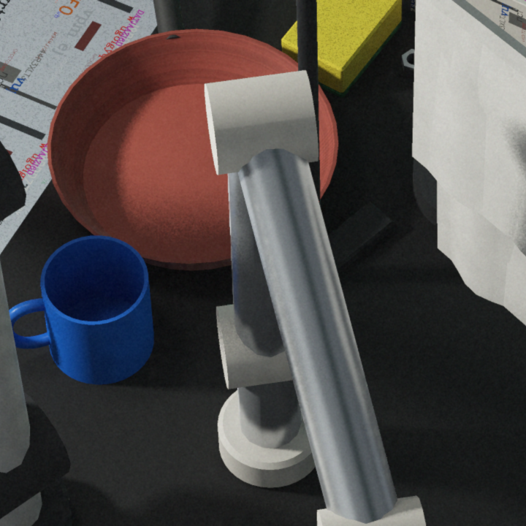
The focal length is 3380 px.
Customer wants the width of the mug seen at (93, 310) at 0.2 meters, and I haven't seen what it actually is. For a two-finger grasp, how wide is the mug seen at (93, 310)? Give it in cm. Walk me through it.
Depth ≈ 268.0 cm
Edges: (40, 278), (153, 340)
Size in the image = √((153 - 40)² + (340 - 278)²) = 129 px
True size = depth × size in the image / focal length = 268.0 × 129 / 3380 = 10.2 cm
